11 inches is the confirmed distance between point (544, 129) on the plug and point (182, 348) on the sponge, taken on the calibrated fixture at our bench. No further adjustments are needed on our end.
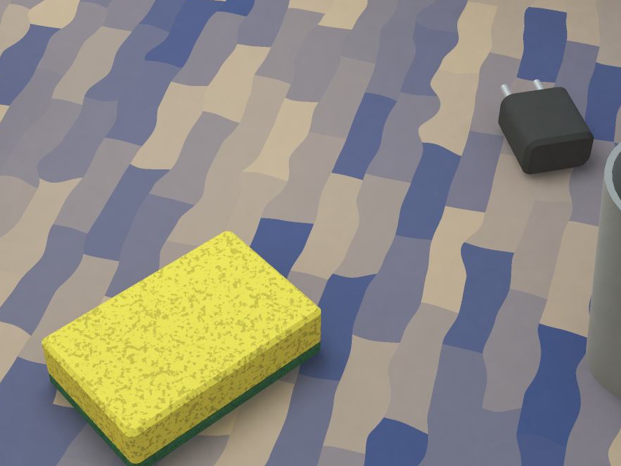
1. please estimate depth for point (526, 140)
30.8 inches
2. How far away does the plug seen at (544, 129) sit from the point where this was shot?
31 inches
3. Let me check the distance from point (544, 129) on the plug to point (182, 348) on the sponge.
11 inches
